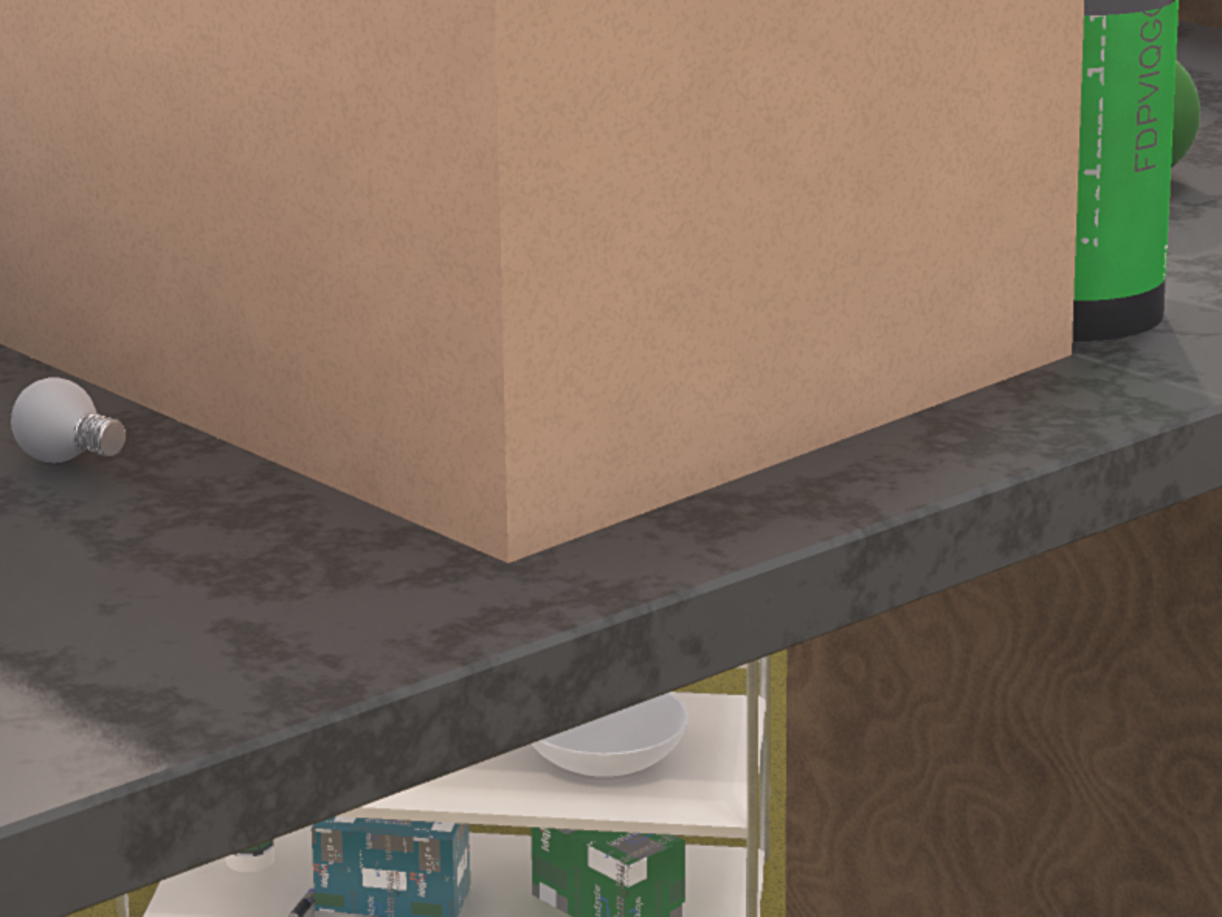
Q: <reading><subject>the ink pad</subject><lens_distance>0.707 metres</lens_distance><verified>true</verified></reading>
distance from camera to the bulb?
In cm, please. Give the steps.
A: Real size: about 3.6 cm
Endpoints: (11, 420), (118, 420)
Size in the image = 118 - 11 = 107 px
Focal length: about 2860 px
Depth = focal length * real size / size in the image = 2860 * 3.6 / 107 = 96.2 cm
